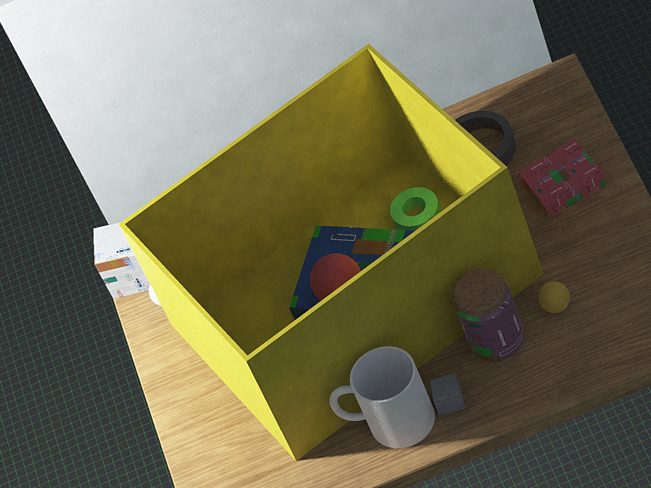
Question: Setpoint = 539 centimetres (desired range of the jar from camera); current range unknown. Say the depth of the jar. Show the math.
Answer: Physical size ≈ 7.0 cm
Edges: (461, 325), (515, 304)
Size in pixels = √((515 − 461)² + (325 − 304)²) = 58 px
Focal length ≈ 2730 px
Distance = focal length × physical size ÷ size in pixels = 2730 × 7.0 ÷ 58 = 329.5 cm
